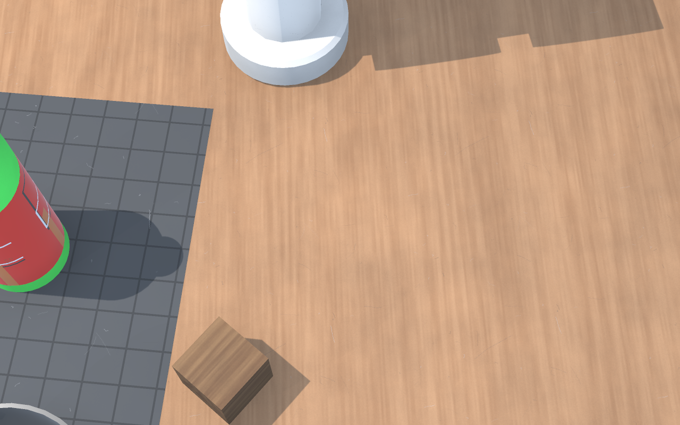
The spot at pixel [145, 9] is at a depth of 84.7cm.
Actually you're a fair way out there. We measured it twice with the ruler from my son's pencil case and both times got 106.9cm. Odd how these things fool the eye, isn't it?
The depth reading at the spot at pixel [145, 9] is 106.9cm.
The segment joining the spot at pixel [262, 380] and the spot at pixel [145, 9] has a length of 45.5cm.
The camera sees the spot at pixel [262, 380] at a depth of 87.2cm.
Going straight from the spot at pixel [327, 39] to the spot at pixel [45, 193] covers 33.2cm.
